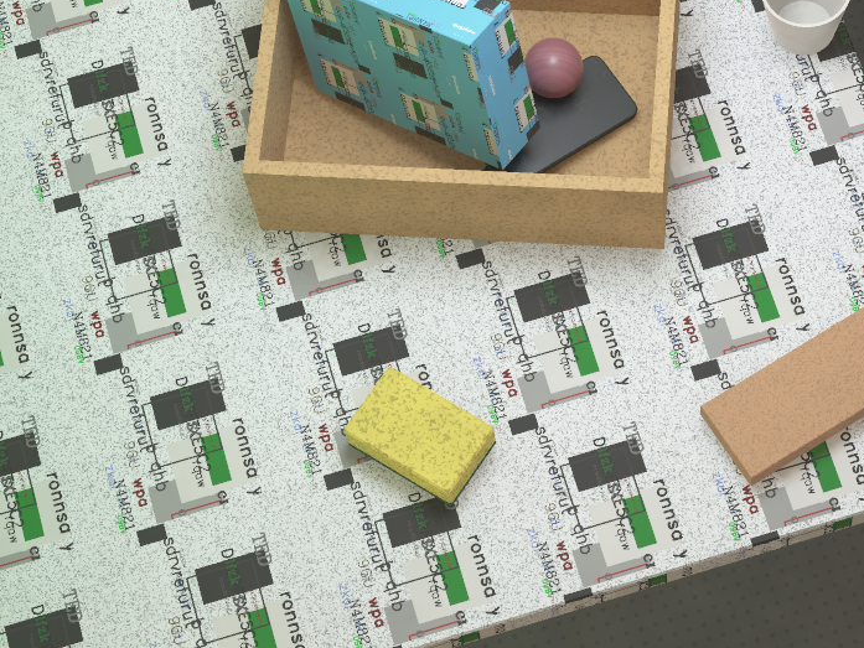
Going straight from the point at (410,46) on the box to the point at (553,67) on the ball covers 0.5 ft.
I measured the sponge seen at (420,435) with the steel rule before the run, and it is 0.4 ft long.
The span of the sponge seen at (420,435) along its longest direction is 0.4 ft.
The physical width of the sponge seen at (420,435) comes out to 0.3 ft.
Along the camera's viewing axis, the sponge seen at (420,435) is 8.4 ft out.
